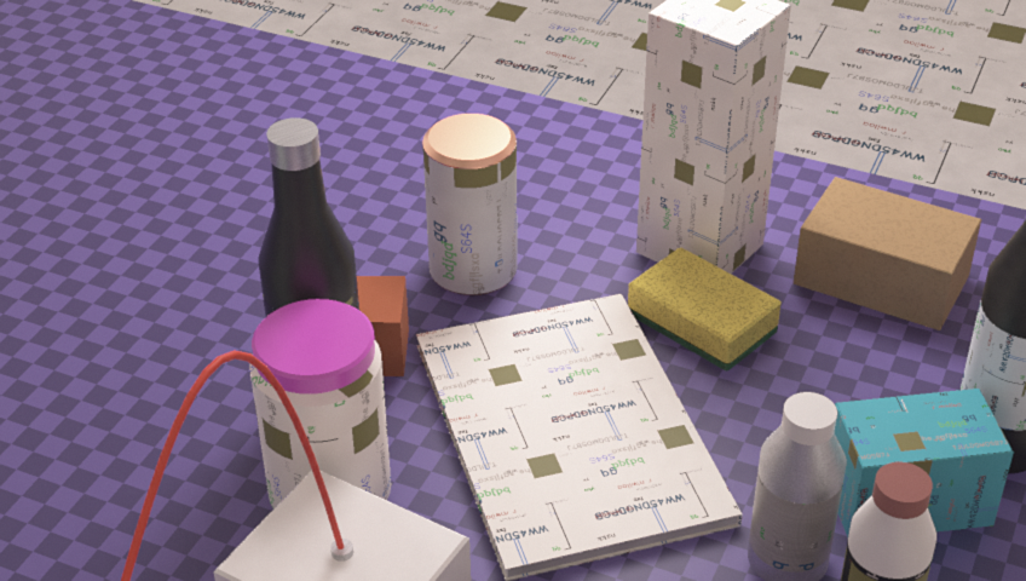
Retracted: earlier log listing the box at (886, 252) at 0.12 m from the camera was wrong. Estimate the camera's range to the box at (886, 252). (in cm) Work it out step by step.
Physical size ≈ 8.6 cm
Edges: (868, 306), (900, 197)
Apparent size = √((900 − 868)² + (306 − 197)²) = 114 px
Focal length ≈ 1610 px
Distance from the camera = focal length × physical size / apparent size = 1610 × 8.6 / 114 = 121.5 cm
